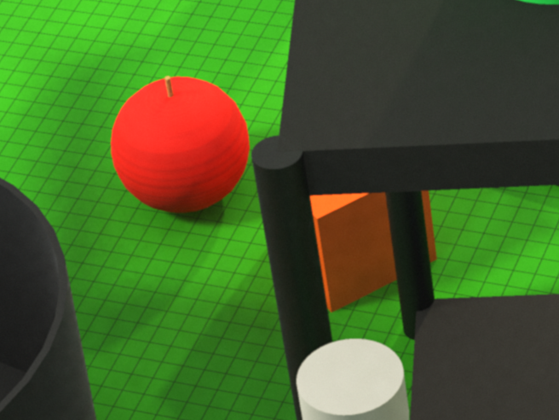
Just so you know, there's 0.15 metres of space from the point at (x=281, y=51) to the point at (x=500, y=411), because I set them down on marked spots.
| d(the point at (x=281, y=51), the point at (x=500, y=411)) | 0.15 metres |
